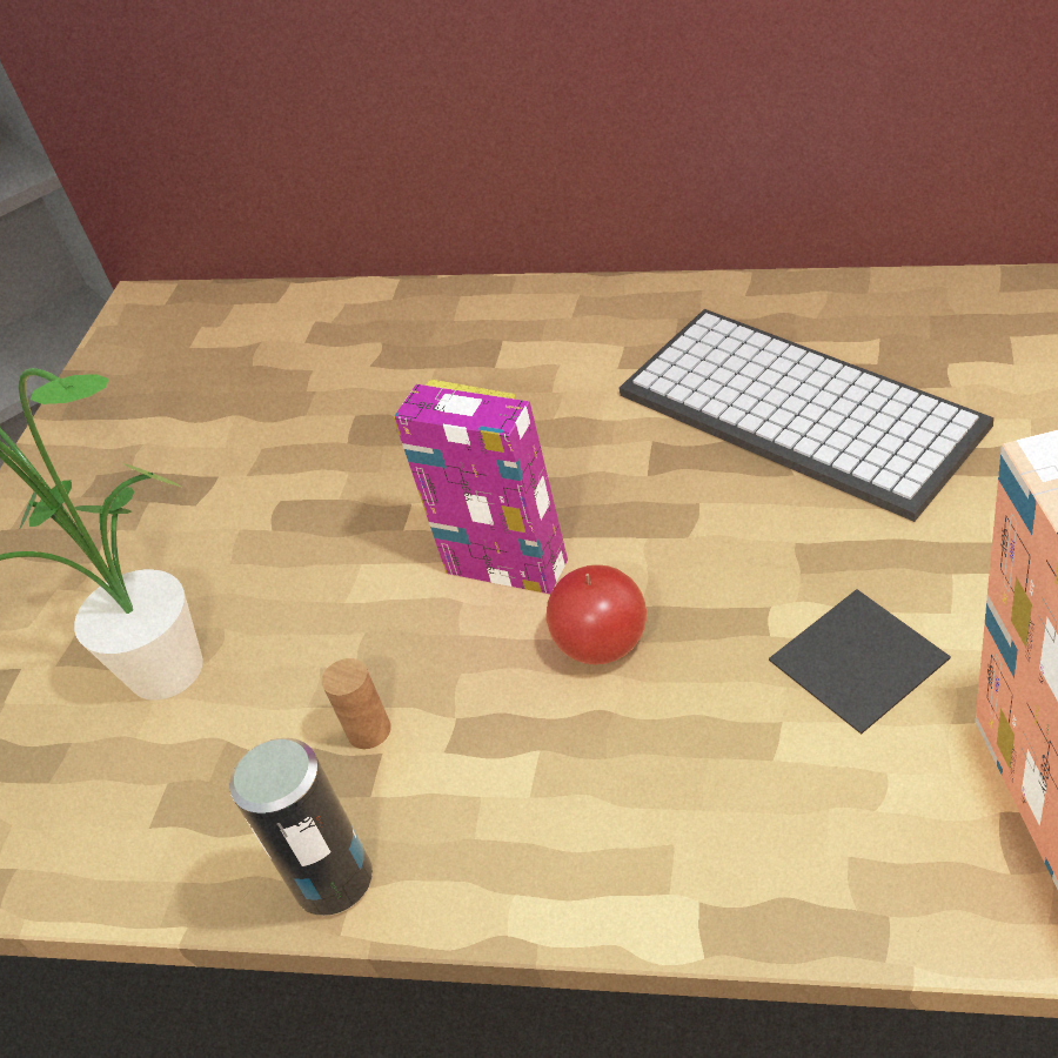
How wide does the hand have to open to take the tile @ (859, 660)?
around 0.09 m
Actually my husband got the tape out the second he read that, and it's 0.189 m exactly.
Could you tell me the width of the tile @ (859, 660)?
0.189 m
